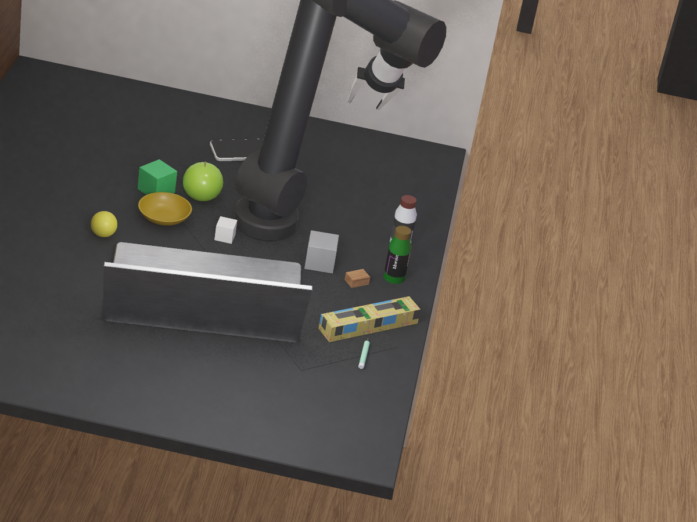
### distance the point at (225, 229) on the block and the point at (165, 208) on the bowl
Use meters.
0.15 metres.

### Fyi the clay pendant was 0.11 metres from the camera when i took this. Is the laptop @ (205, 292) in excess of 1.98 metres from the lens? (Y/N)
Y.

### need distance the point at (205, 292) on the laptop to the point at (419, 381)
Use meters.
1.29 metres.

